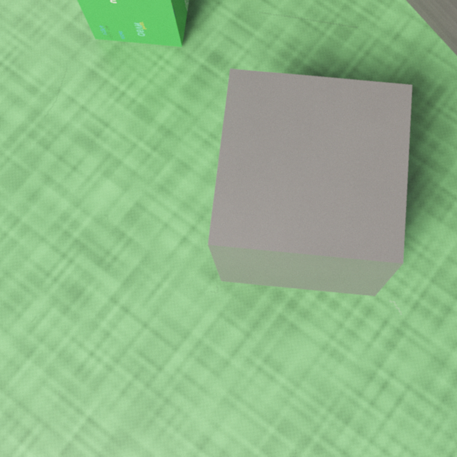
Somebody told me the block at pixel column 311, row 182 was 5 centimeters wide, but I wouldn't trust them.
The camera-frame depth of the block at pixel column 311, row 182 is 21 centimeters.
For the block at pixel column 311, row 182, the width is 6 centimeters.
